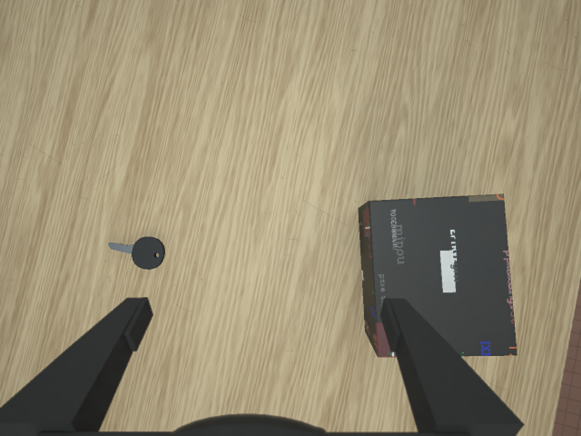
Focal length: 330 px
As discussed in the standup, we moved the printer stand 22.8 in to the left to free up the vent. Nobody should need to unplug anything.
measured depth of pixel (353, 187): 9.8 in
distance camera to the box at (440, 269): 7.4 in
